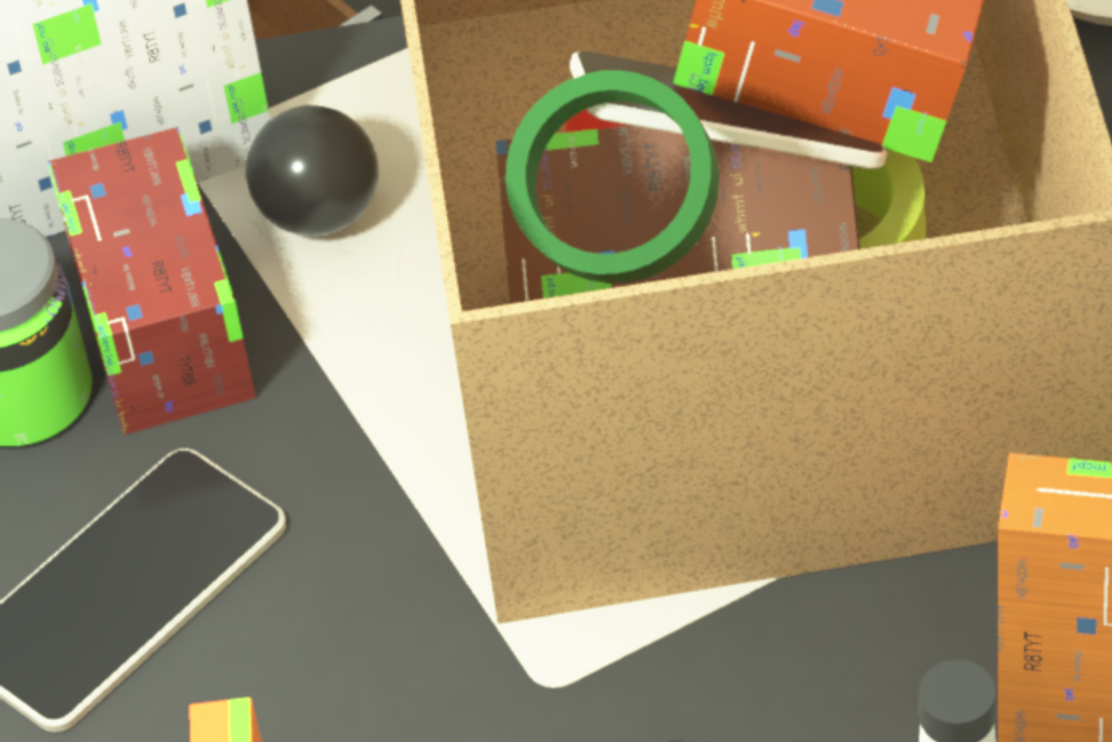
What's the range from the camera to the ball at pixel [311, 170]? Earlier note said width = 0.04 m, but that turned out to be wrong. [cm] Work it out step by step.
Physical size: about 6.5 cm
Edge pixels: (245, 170), (377, 170)
Size in the image = 377 - 245 = 132 px
Focal length: about 3940 px
Depth = focal length * physical size / size in the image = 3940 * 6.5 / 132 = 194.0 cm
